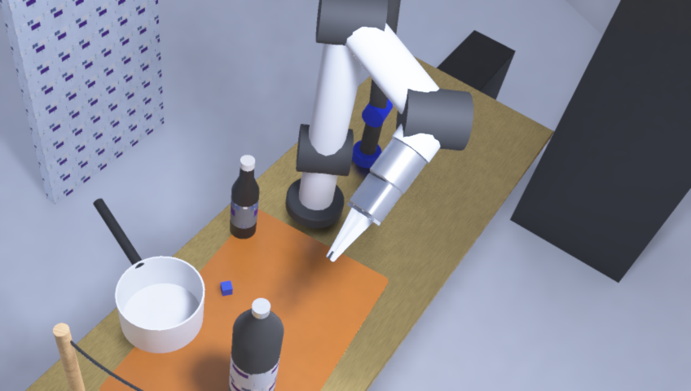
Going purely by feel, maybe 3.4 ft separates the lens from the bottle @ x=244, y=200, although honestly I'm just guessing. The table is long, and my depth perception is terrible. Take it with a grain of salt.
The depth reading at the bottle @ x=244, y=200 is 5.2 ft.
